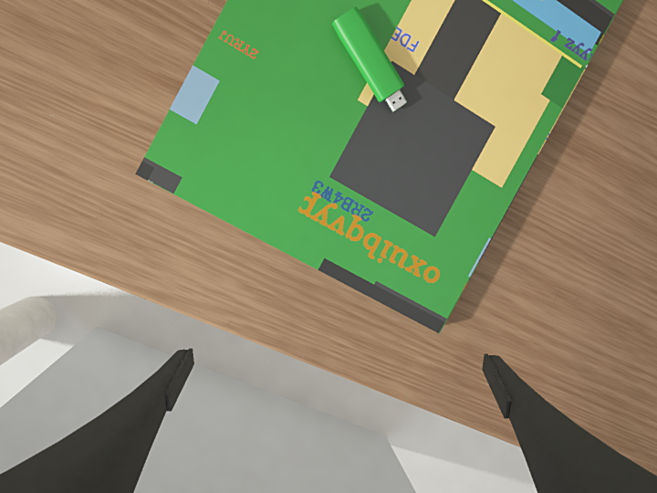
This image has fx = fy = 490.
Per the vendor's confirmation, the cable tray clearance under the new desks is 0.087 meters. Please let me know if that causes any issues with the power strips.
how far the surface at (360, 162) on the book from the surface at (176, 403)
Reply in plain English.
Straight-line distance, the surface at (360, 162) on the book to the surface at (176, 403): 0.791 meters.
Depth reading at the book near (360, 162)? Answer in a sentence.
The distance between the lens and the book near (360, 162) is 0.232 meters.
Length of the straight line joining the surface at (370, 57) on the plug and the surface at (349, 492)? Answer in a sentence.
In the real scene, the surface at (370, 57) on the plug and the surface at (349, 492) are separated by 0.82 meters, point to point.
